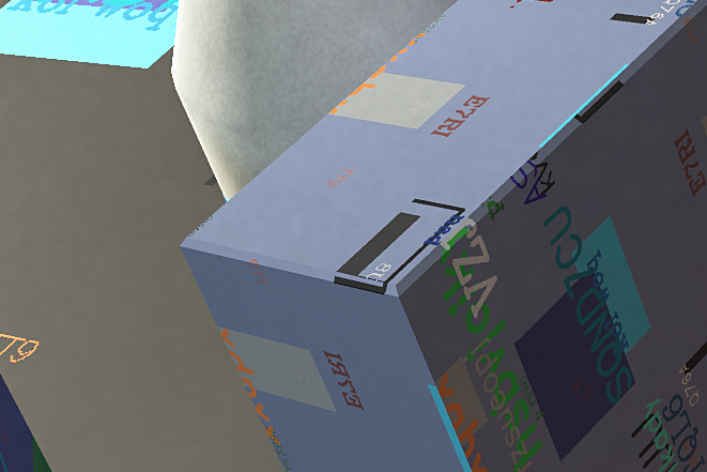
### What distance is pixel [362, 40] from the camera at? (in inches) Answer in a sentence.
It's 14.5 in away.

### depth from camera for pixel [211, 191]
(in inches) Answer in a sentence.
Pixel [211, 191] sits about 26.2 in away.

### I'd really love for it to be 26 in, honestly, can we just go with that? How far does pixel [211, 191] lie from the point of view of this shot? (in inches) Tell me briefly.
26.2 in from the camera.

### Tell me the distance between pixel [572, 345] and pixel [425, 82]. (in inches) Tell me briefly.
About 1.5 in, straight-line.

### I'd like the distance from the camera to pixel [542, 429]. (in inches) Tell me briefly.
About 11.8 in from the camera.

